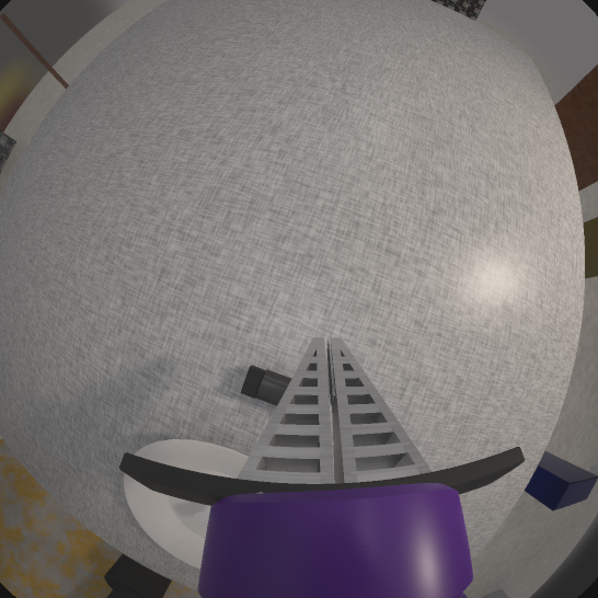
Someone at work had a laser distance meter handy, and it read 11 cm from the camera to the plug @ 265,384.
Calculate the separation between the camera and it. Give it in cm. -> 11 cm.
